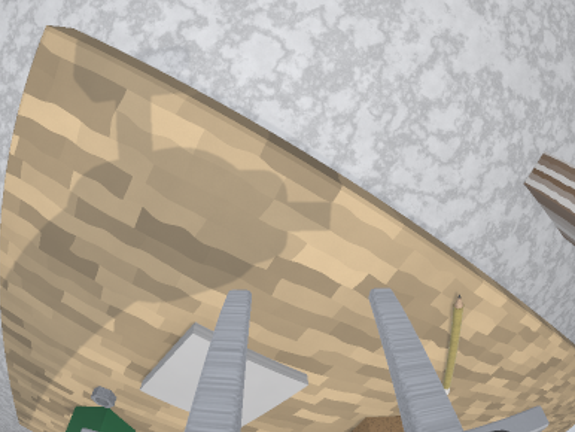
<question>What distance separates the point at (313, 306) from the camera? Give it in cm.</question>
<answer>18.1</answer>
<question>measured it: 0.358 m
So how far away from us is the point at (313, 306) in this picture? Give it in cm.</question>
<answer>35.8</answer>
